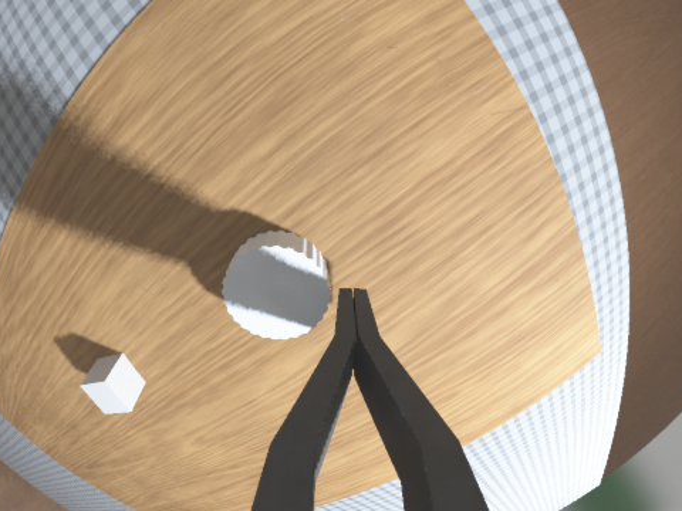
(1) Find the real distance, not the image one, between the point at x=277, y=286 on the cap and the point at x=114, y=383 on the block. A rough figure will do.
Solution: roughly 11 cm
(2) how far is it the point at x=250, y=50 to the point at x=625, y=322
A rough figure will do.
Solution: roughly 28 cm
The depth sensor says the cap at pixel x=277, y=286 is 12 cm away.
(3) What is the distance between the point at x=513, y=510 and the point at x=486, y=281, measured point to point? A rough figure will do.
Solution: roughly 44 cm
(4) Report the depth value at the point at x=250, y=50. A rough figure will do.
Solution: roughly 10 cm
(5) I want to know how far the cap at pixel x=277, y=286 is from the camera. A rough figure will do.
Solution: 12 cm
